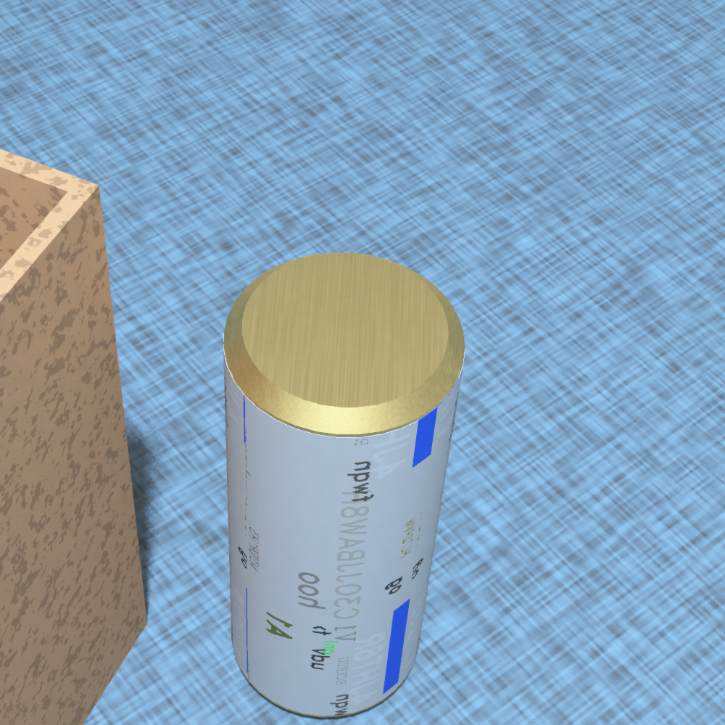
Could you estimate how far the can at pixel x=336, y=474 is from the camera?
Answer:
325 millimetres
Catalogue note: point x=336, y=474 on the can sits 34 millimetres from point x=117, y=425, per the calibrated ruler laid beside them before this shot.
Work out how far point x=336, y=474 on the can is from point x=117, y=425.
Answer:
34 millimetres
